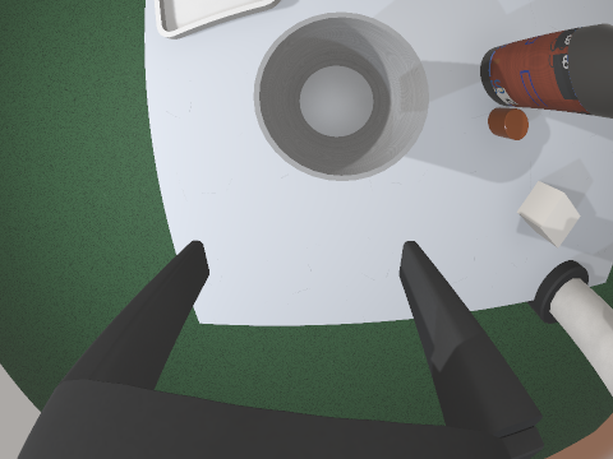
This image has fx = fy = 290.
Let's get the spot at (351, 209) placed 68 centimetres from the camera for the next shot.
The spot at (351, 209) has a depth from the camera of 24 centimetres.
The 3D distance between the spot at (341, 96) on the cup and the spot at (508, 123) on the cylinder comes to 14 centimetres.
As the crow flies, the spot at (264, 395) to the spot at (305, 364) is 37 centimetres.
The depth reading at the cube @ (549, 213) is 19 centimetres.
